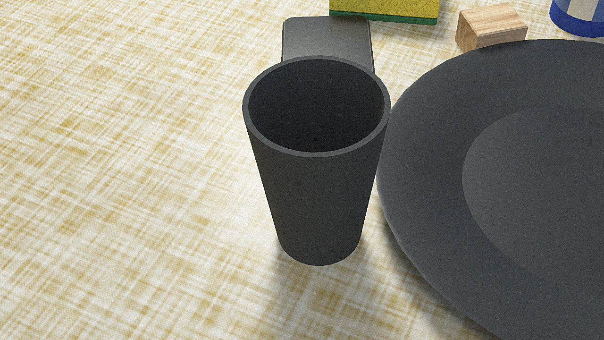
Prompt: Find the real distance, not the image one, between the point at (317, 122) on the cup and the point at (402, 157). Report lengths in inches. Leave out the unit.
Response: 2.9

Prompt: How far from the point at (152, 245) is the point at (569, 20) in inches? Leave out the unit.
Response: 14.1

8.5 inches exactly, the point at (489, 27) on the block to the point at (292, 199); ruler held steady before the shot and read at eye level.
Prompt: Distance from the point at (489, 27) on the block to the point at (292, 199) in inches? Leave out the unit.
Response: 8.5

